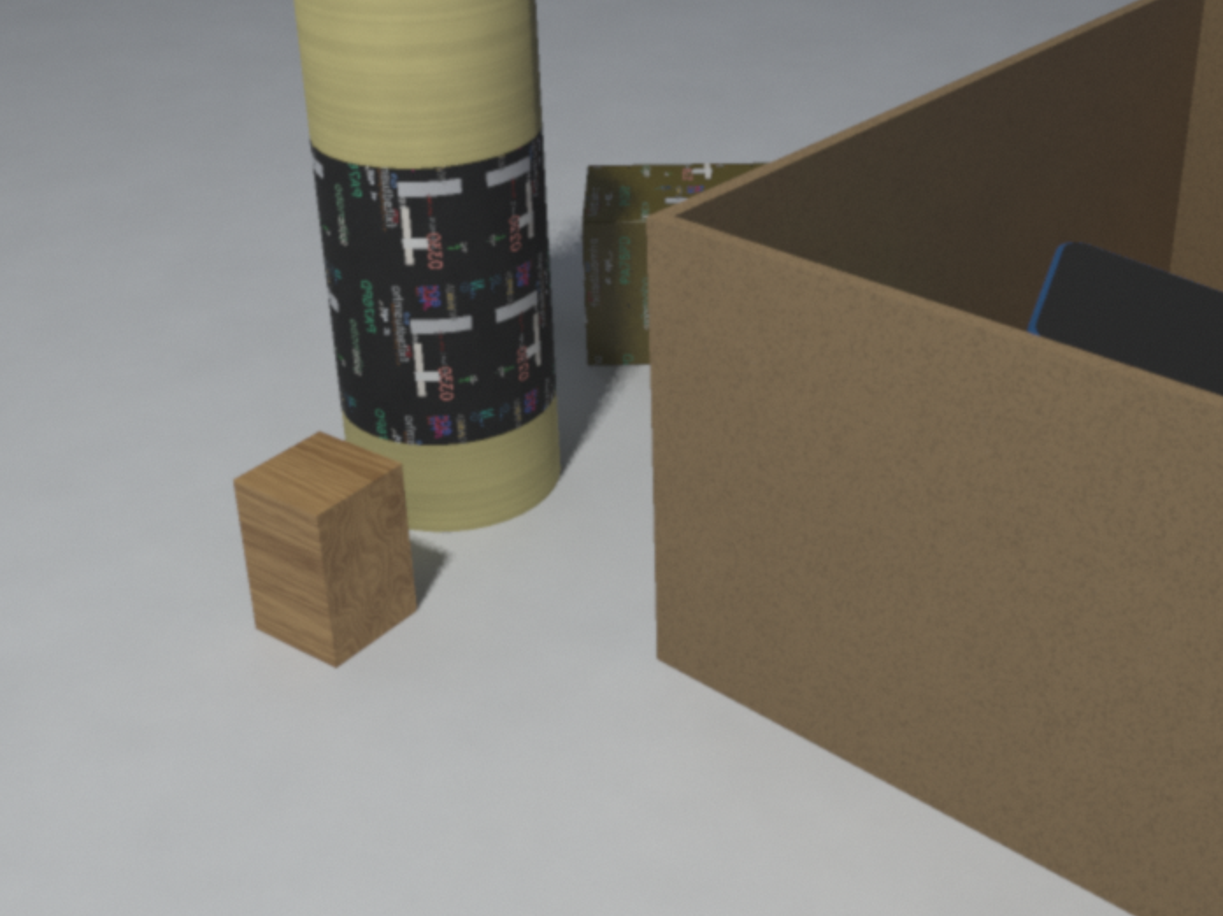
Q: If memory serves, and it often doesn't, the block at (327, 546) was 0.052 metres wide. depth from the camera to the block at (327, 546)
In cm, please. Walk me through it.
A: True size ≈ 5.7 cm
Opposite edges: (247, 562), (408, 537)
Apparent size = √((408 − 247)² + (562 − 537)²) = 163 px
Focal length ≈ 1700 px
Depth = focal length × true size / apparent size = 1700 × 5.7 / 163 = 59.4 cm
